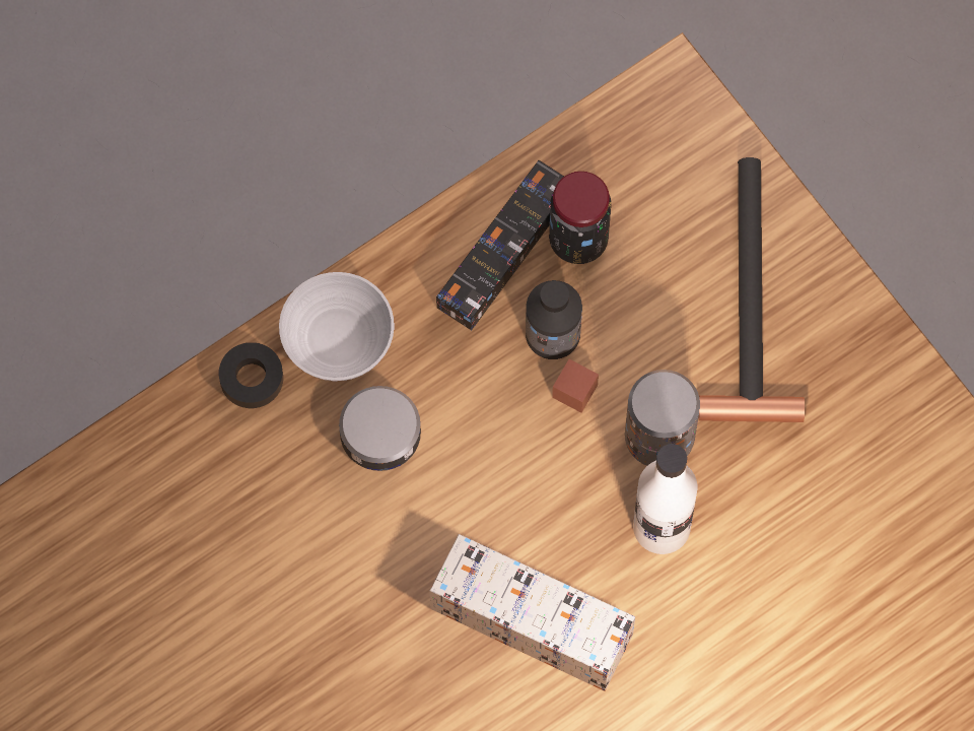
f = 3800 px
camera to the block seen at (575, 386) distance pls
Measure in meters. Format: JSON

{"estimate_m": 3.98}

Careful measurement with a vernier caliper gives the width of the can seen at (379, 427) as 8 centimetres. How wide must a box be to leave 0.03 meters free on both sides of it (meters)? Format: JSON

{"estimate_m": 0.14}

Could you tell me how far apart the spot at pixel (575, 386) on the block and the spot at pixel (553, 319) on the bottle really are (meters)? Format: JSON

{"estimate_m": 0.08}

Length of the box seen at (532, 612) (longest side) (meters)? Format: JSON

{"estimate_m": 0.19}

